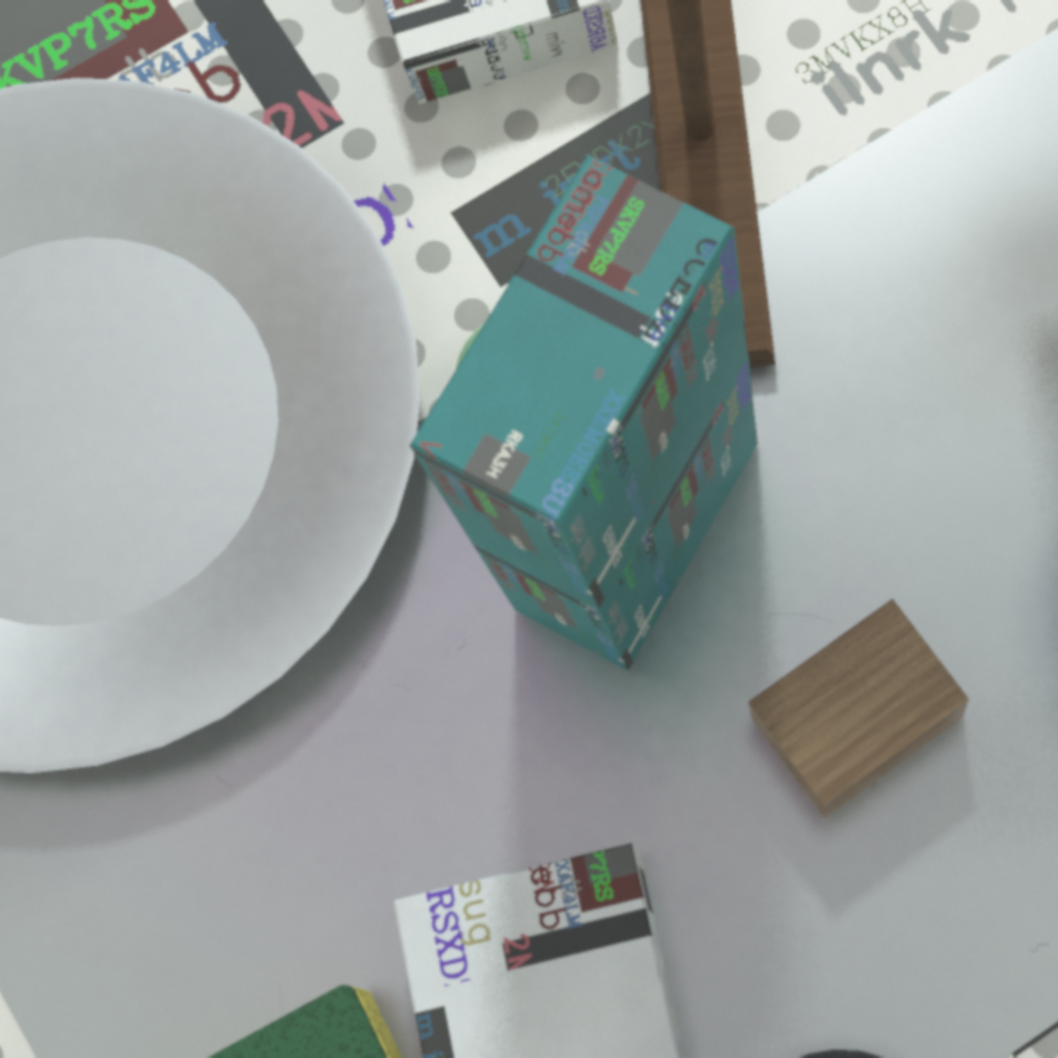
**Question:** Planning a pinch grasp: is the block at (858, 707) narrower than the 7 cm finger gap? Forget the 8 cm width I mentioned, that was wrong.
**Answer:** yes

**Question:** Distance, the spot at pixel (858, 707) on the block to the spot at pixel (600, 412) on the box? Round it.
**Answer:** 16 cm

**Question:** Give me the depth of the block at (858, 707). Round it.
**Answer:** 62 cm

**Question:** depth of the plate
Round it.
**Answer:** 67 cm

